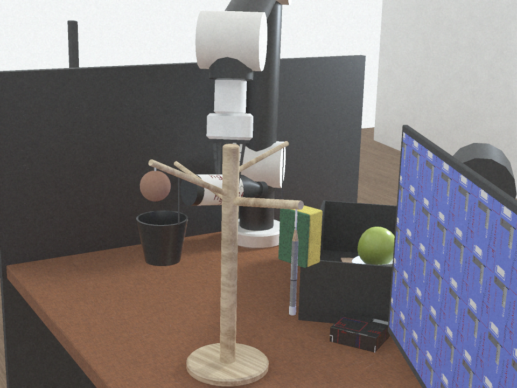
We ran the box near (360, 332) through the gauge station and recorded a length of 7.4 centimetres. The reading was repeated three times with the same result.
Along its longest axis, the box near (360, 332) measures 7.4 centimetres.
